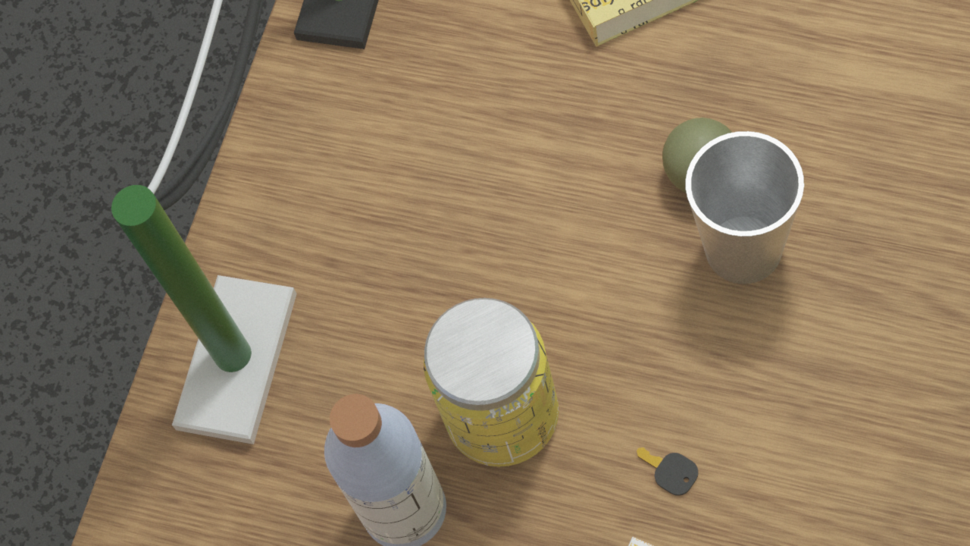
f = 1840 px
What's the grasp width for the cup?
That'd be about 7.7 cm.
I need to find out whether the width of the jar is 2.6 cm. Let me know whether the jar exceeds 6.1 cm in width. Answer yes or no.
yes
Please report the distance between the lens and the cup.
The depth is 132.5 cm.
